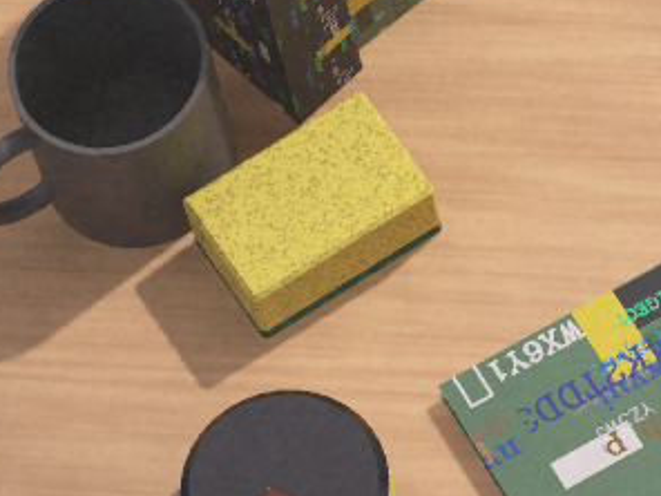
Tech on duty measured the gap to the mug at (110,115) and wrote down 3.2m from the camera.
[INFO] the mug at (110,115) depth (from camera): 3.2m.
